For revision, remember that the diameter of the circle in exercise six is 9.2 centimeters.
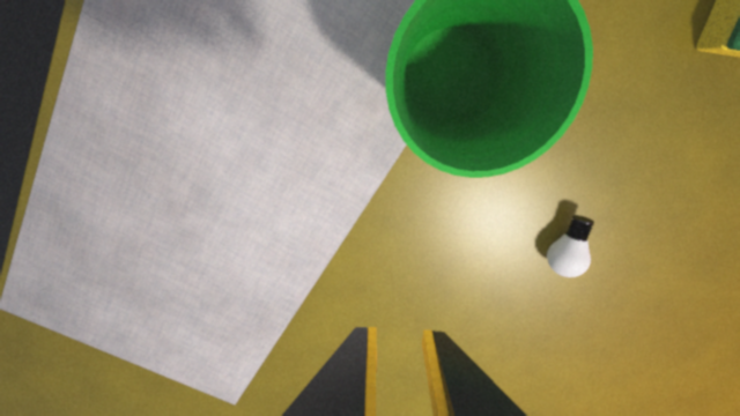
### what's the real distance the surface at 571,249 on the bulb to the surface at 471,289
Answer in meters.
0.077

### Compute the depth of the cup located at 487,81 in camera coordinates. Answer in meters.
0.217

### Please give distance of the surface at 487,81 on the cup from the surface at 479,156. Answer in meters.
0.074

